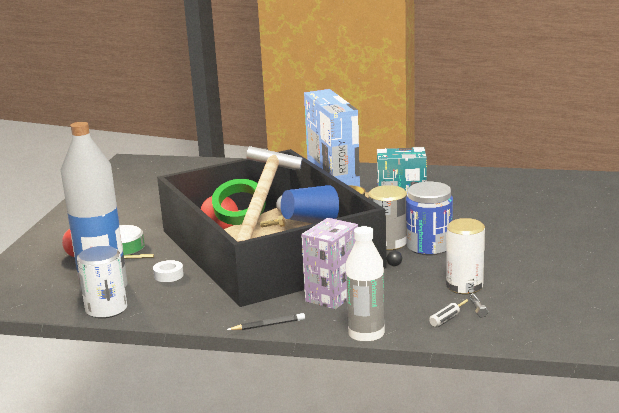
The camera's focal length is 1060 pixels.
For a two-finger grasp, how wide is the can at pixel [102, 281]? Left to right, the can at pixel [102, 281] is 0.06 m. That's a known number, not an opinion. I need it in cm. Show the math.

True size ≈ 6.0 cm (given)
So the width is 6.0 cm.
